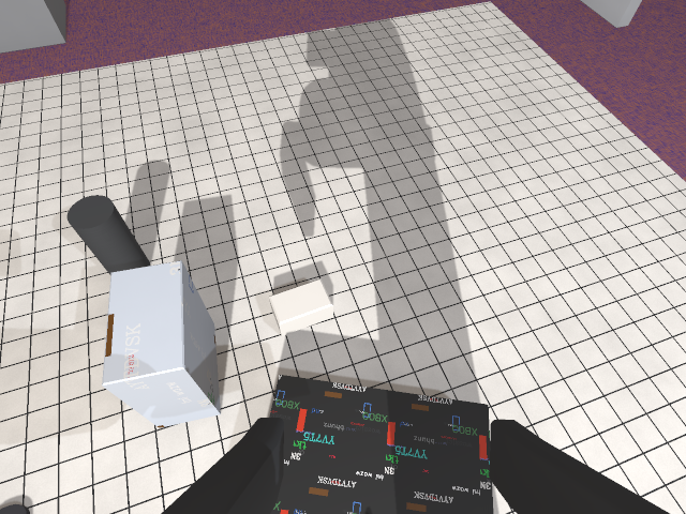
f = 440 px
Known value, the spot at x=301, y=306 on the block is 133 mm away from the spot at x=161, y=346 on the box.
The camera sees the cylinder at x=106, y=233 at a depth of 360 mm.
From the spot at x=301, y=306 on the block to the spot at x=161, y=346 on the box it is 133 mm.
